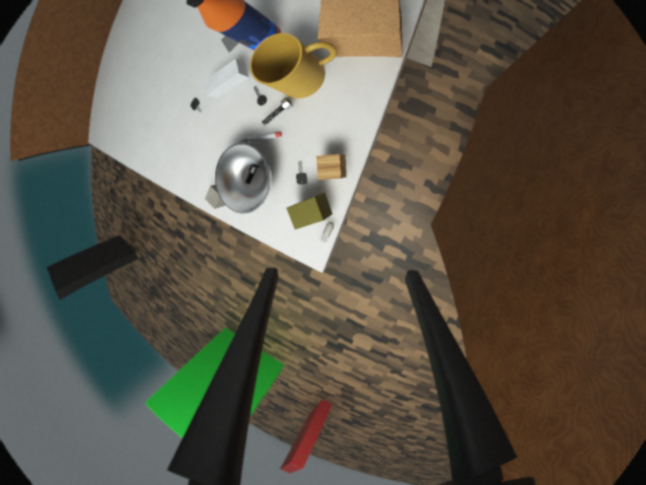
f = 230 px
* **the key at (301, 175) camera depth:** 398 millimeters
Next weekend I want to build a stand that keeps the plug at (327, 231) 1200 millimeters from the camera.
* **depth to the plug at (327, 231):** 405 millimeters
